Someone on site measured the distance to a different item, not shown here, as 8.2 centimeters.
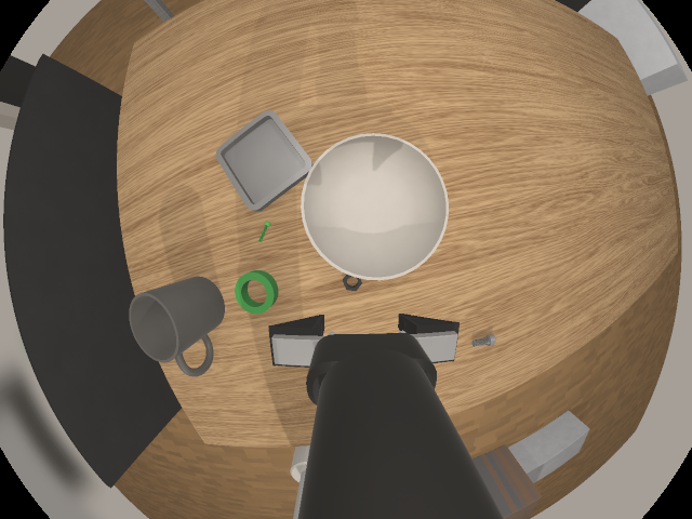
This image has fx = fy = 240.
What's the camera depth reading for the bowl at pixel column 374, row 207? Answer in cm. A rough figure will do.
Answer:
27 centimeters
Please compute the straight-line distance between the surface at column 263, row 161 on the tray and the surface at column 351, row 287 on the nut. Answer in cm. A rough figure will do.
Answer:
18 centimeters
